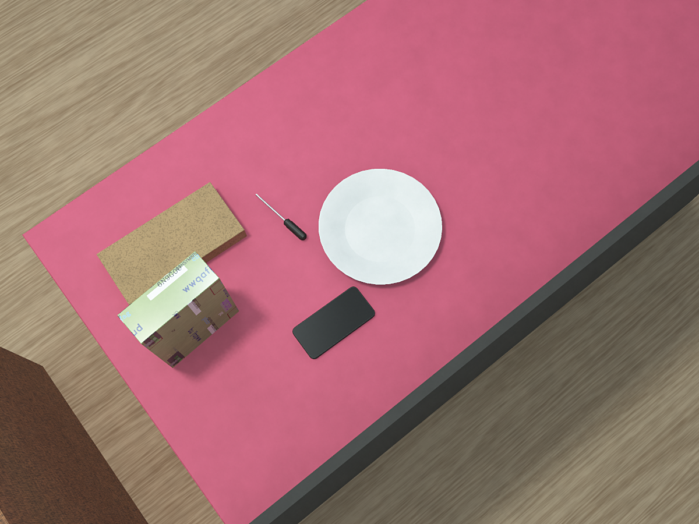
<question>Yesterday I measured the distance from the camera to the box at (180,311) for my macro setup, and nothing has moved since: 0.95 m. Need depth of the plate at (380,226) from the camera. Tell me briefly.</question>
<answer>1.16 m.</answer>
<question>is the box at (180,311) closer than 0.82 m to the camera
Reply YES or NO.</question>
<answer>NO</answer>
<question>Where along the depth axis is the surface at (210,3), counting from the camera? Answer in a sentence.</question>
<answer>The camera is 1.87 m from the surface at (210,3).</answer>
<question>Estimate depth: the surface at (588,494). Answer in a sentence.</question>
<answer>It's 1.52 m away.</answer>
